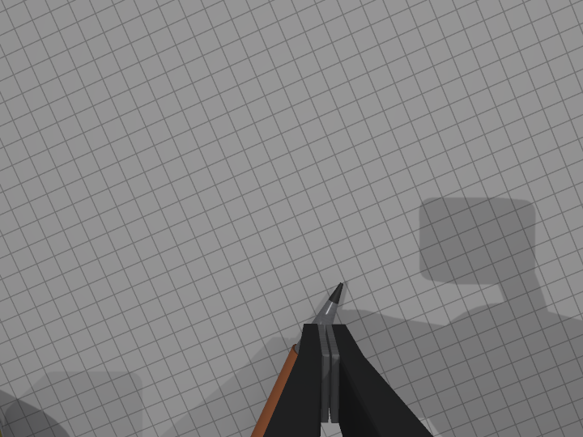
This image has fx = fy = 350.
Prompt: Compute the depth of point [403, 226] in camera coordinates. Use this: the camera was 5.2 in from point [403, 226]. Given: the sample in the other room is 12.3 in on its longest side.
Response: 5.2 in.

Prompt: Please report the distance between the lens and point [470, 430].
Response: 5.3 in.

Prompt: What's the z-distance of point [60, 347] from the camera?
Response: 5.4 in.

